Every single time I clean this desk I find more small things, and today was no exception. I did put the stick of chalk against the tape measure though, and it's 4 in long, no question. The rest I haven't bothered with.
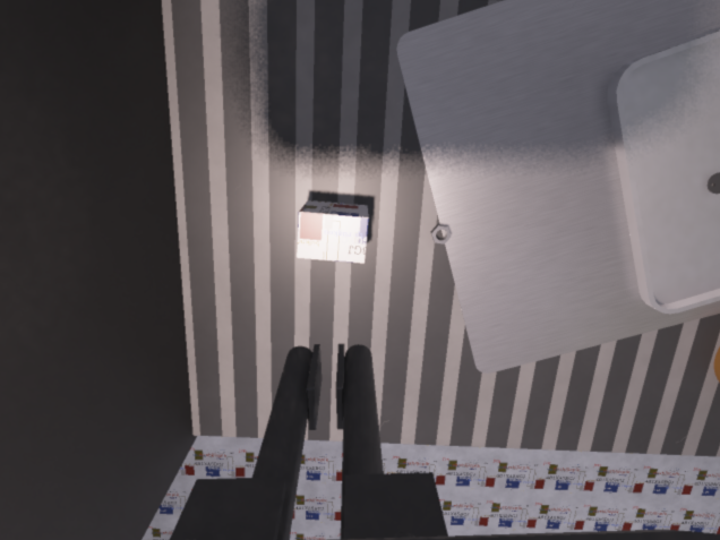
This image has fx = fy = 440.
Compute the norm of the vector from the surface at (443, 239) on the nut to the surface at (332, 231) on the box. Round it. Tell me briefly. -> Looks like 6 in.
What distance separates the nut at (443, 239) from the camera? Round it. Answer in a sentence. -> It's roughly 20 in from the lens.
